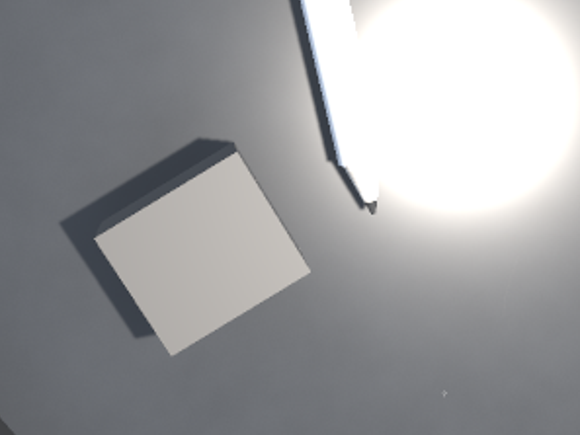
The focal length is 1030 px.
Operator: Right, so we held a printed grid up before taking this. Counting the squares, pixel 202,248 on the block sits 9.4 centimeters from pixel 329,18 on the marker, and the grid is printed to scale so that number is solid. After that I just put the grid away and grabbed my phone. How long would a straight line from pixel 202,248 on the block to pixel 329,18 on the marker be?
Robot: Straight line: 9.4 centimeters.
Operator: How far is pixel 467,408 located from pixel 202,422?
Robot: 10.7 centimeters
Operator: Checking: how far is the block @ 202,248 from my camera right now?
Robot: Depth: 36.5 centimeters.
